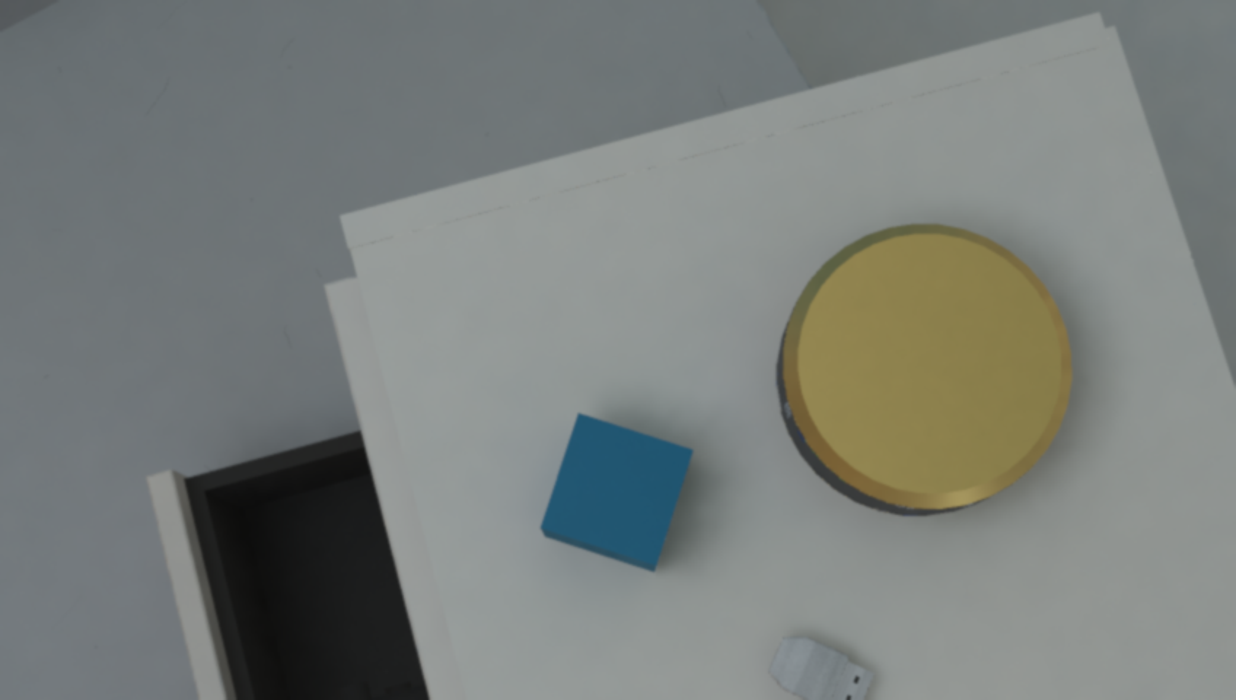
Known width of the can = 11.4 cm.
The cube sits 74.6 cm from the camera.
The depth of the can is 75.4 cm.
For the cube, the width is 4.6 cm.
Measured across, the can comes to 11.4 cm.
